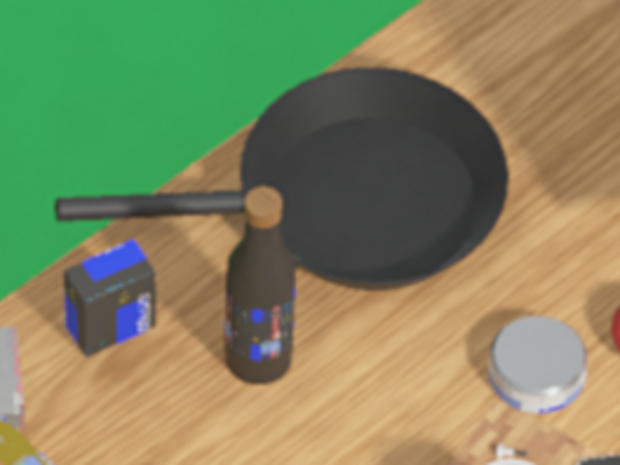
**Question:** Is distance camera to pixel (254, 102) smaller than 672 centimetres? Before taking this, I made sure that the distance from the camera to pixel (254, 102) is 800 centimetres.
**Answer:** nope

